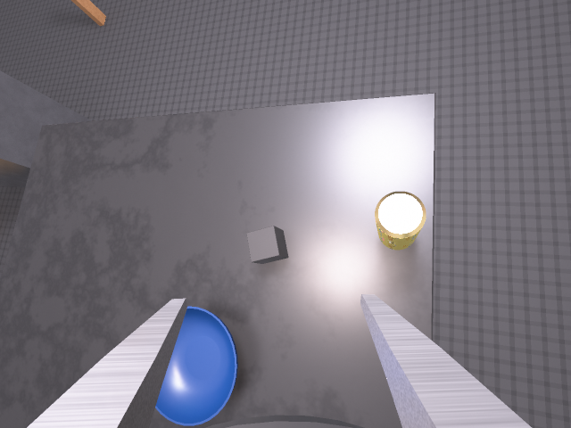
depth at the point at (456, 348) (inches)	40
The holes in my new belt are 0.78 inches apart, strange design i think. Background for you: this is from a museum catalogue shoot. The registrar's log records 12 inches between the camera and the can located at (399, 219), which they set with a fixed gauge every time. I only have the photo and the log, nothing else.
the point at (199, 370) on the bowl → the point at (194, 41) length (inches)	62.1
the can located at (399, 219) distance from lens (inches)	12
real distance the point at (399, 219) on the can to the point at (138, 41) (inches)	74.6
